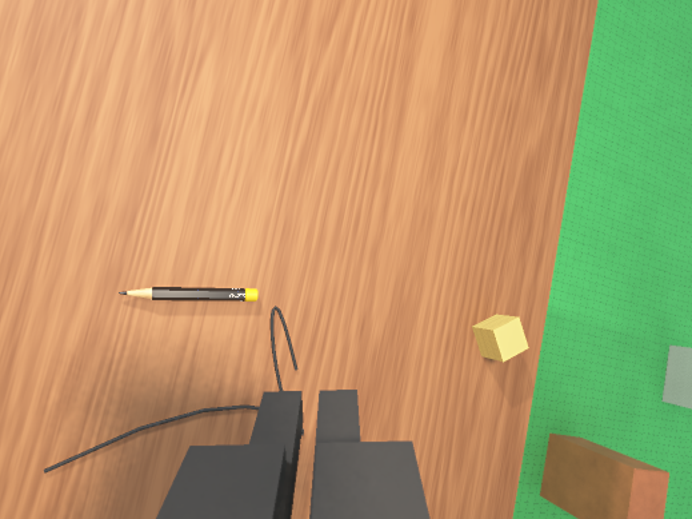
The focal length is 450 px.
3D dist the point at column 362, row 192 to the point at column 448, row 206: 0.09 m
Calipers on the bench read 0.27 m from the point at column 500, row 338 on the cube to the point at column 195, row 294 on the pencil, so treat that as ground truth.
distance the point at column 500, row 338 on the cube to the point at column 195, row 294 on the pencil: 0.27 m
